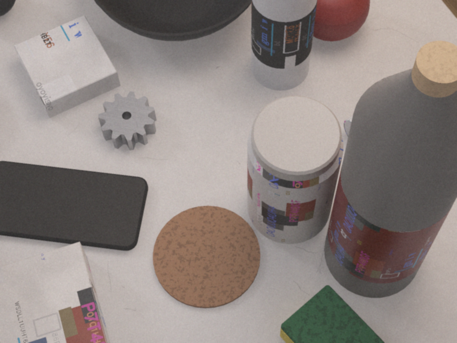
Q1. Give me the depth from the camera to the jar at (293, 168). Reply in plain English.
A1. It's roughly 655 millimetres from the lens.

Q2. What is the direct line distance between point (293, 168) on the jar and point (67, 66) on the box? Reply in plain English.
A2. ~300 millimetres

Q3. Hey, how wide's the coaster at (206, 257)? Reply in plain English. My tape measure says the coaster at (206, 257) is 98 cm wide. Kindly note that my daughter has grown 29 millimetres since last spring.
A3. That 98 cm doesn't fit this picture. I'd estimate 98 millimetres.

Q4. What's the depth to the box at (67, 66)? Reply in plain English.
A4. Somewhere near 842 millimetres.

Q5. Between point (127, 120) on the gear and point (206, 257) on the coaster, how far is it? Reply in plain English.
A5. That's roughly 157 millimetres.

